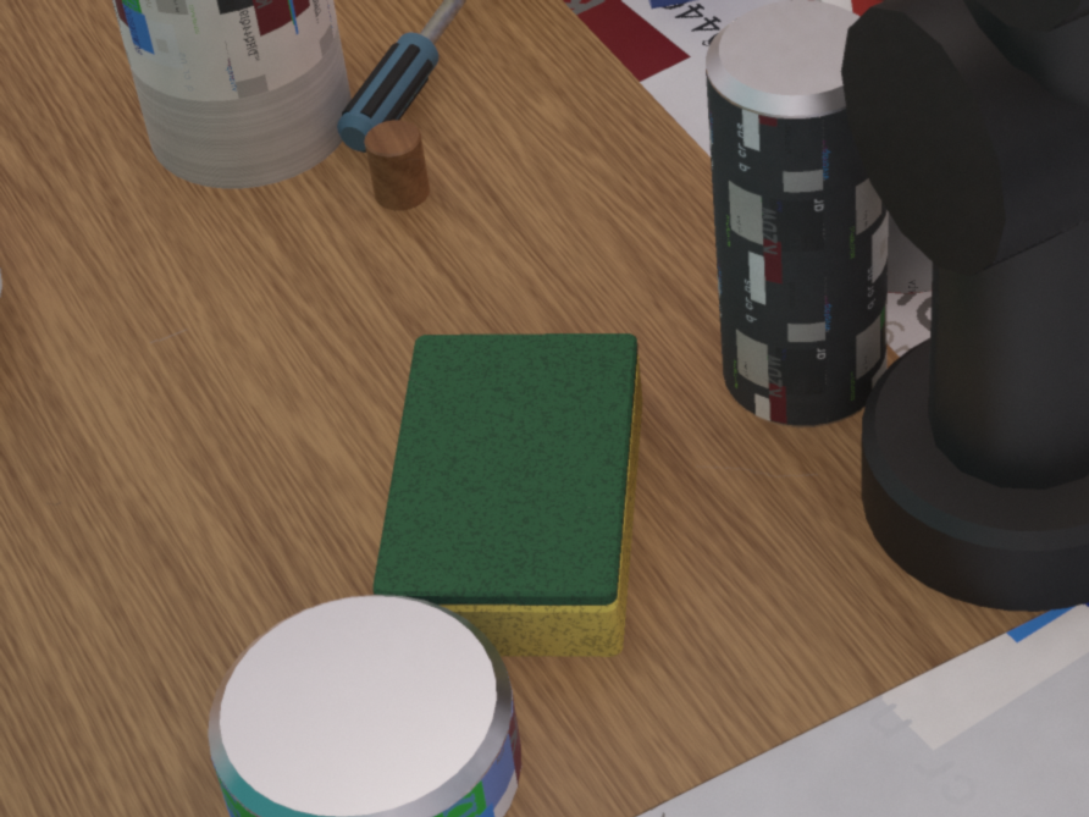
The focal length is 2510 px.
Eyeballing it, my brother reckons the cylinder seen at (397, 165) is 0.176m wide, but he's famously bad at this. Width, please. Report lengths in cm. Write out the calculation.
Distance ≈ 88.0 cm
Edges: (370, 169), (424, 160)
Size in the image = √((424 − 370)² + (169 − 160)²) = 55 px
Real size = distance × size in the image / focal length = 88.0 × 55 / 2510 = 1.9 cm
